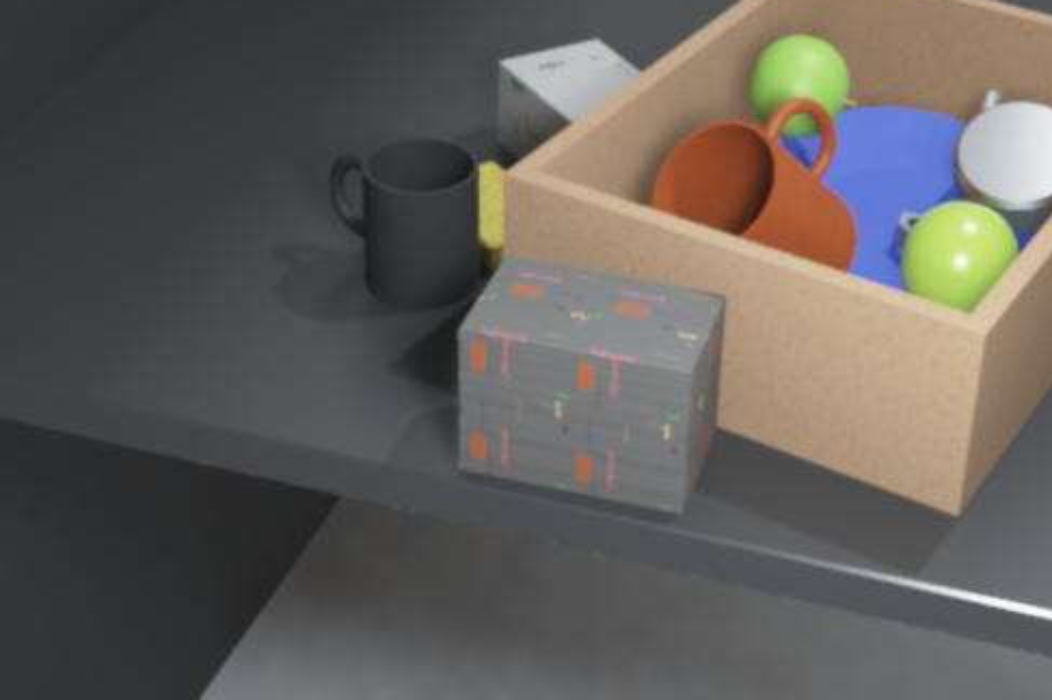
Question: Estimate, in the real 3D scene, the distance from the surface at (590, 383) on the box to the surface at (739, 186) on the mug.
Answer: around 23 centimeters

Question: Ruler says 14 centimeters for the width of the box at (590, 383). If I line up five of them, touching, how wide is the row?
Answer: 70 centimeters

